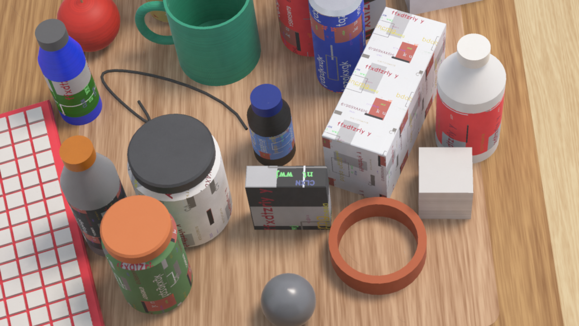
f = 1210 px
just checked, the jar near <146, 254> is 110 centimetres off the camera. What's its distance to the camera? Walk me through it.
Distance ≈ 110.0 cm (as stated)
No estimate is needed, so the answer is 110.0 cm.
